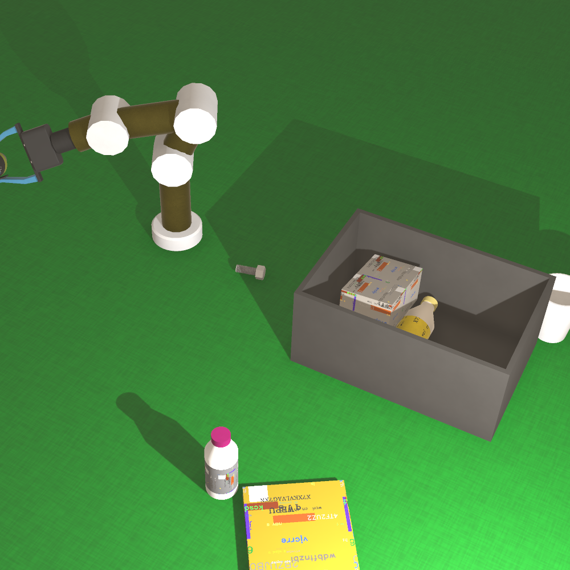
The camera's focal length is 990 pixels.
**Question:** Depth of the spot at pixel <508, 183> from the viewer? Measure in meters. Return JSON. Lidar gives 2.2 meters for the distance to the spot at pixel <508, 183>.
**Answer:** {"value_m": 2.2}

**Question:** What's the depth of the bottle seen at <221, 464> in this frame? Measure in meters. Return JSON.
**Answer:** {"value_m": 1.51}

